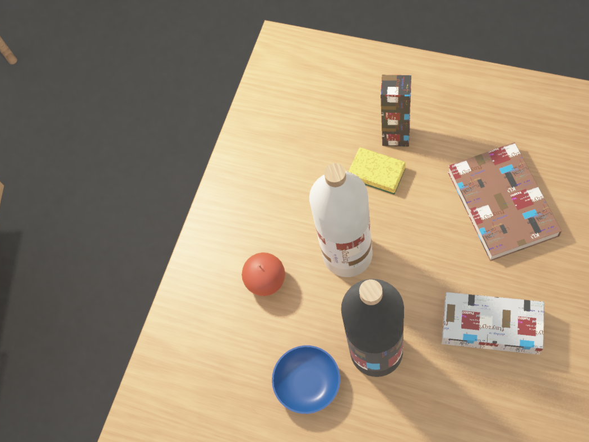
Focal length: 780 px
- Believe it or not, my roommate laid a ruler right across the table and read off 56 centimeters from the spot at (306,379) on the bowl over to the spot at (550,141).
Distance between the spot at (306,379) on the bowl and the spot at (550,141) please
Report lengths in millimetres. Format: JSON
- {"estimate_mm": 560}
